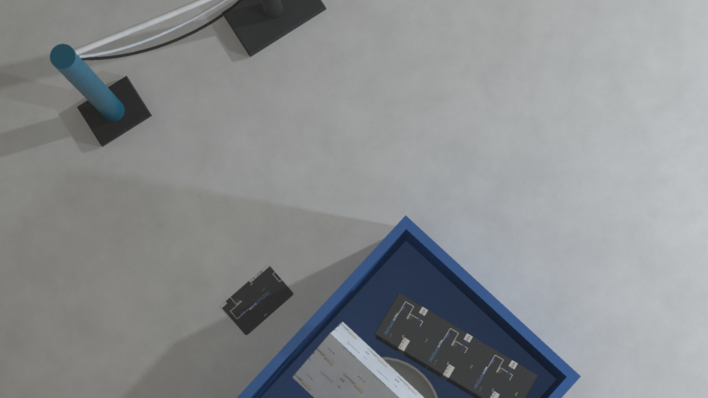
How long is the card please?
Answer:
0.08 m
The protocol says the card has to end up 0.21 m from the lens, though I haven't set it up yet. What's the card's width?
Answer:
0.05 m
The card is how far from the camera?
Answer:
2.66 m
